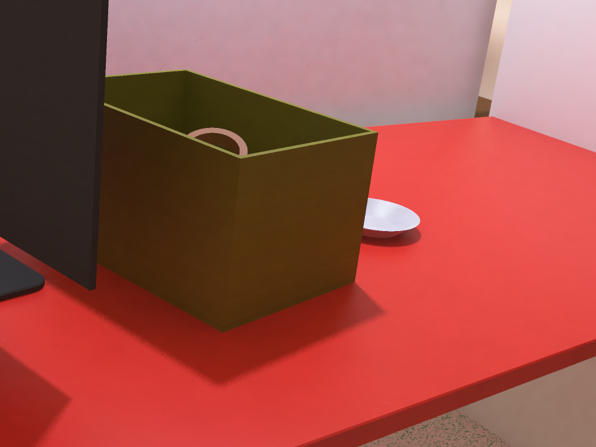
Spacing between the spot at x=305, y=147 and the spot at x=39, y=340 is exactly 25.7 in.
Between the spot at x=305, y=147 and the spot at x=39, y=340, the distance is 25.7 in.
